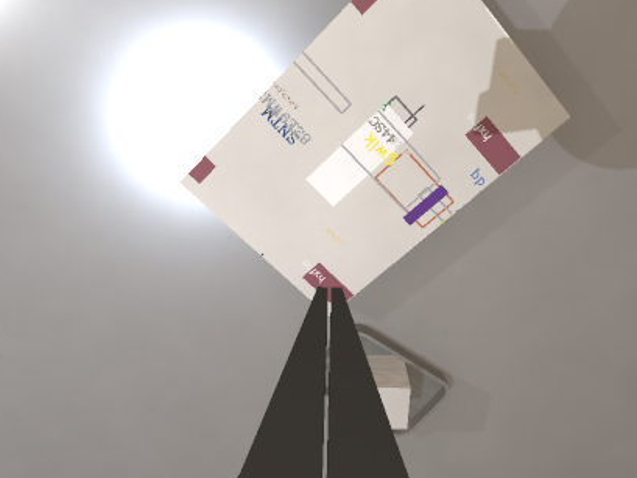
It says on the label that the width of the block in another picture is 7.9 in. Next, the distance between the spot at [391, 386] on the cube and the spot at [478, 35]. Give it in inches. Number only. 8.7
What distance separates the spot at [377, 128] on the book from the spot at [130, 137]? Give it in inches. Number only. 6.1
